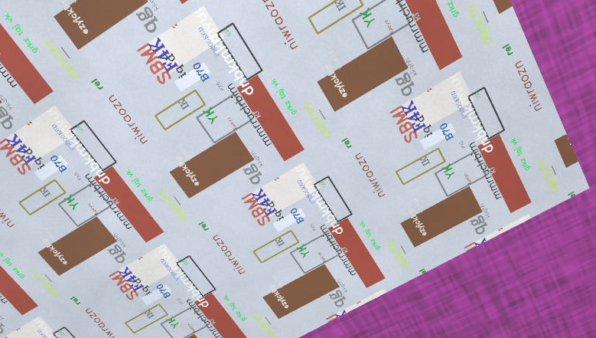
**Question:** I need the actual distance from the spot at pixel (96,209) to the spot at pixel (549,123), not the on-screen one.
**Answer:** 0.2 m

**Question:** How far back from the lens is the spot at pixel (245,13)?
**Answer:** 0.181 m

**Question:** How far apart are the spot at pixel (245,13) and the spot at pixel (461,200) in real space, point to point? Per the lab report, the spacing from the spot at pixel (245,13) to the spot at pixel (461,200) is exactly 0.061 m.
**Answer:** 0.061 m

